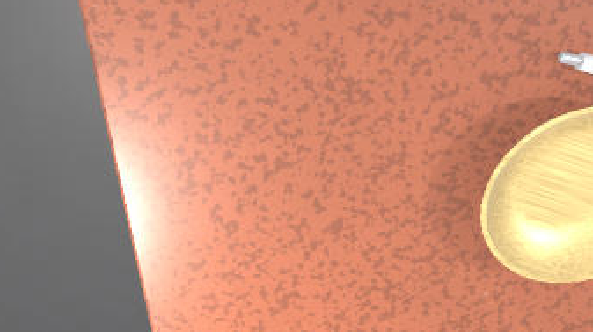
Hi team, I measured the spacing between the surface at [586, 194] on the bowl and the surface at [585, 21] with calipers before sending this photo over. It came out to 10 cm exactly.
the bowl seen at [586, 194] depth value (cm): 39
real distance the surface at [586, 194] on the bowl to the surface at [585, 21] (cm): 10
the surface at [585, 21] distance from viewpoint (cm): 35
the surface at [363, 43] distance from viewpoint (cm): 35
